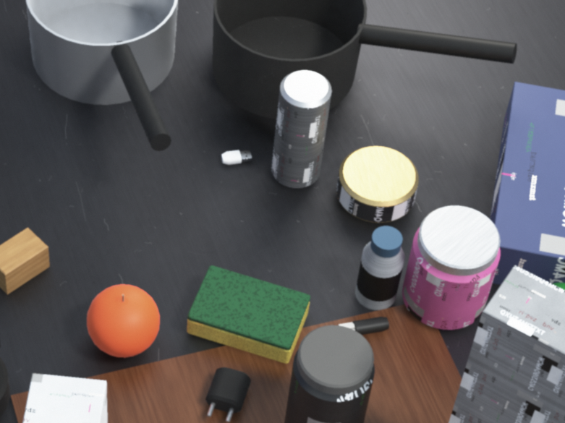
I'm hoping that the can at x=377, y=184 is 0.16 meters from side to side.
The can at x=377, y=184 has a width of 0.08 meters.
